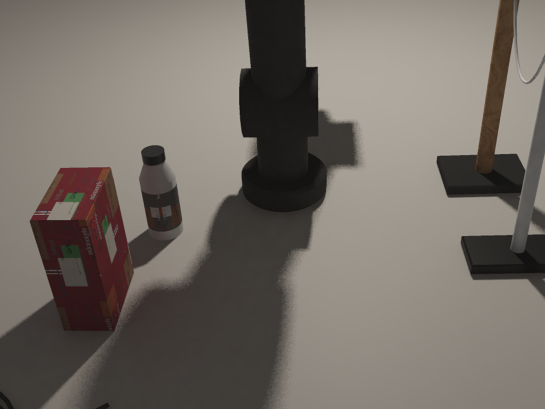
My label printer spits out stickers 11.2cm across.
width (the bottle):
4.7cm
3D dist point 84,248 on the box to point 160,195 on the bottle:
18.2cm
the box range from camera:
71.3cm
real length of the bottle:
13.2cm
